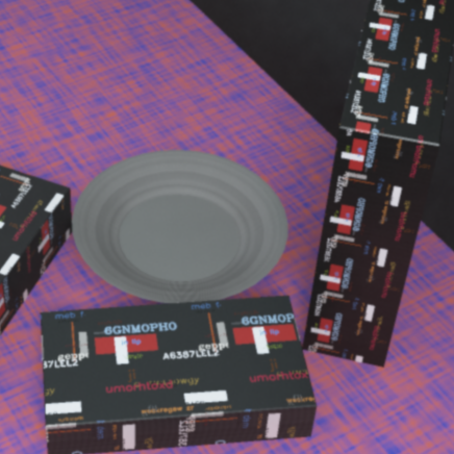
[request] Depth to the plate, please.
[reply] 91.3 cm
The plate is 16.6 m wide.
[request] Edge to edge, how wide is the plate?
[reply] Roughly 16.6 cm. The 16.6 m figure must have the wrong number or unit.
